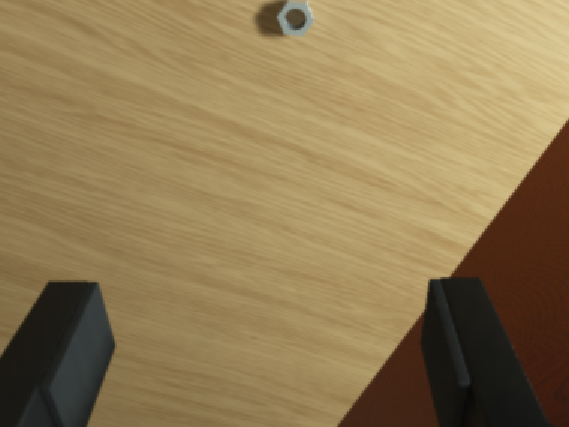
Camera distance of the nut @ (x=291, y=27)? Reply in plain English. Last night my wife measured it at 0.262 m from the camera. Along the camera's viewing axis, the nut @ (x=291, y=27) is 0.262 m out.
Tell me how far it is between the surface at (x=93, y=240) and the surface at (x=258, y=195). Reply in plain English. A string stretched from the surface at (x=93, y=240) to the surface at (x=258, y=195) would measure 0.106 m.
